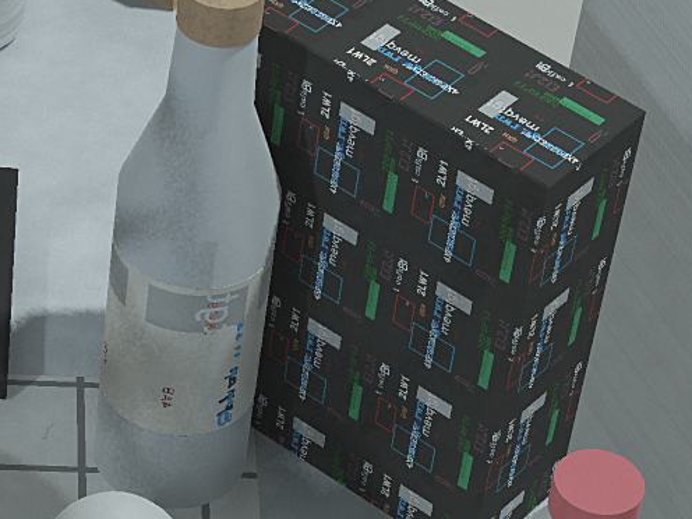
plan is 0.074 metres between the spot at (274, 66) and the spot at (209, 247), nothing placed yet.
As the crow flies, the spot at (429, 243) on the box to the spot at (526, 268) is 0.043 metres.
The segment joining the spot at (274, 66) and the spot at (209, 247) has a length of 0.071 metres.
